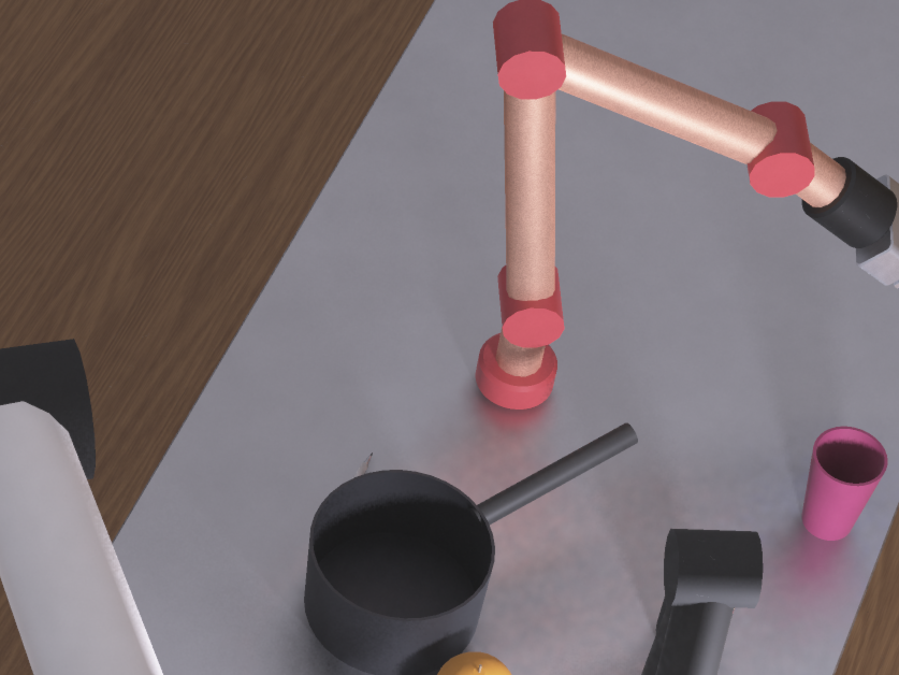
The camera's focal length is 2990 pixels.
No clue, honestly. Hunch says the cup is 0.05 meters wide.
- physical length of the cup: 0.11 meters.
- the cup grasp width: 0.06 meters.
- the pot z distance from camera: 2.82 meters.
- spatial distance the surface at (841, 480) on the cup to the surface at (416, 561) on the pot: 0.41 meters.
